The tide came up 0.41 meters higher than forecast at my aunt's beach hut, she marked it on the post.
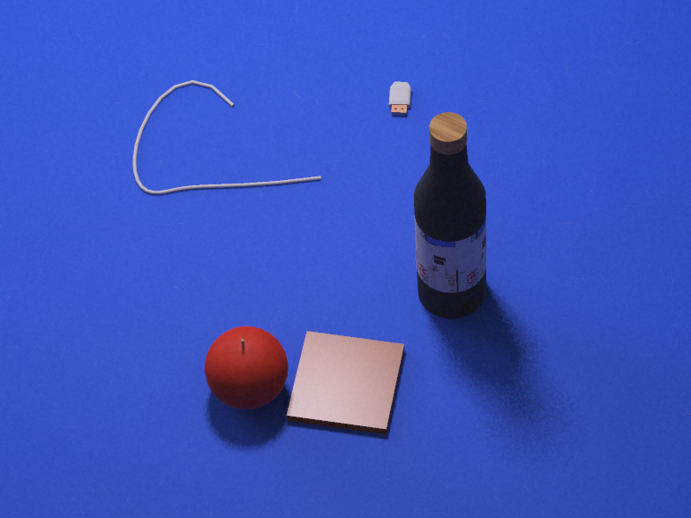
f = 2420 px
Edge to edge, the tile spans 0.08 meters.
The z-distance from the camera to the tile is 2.05 meters.
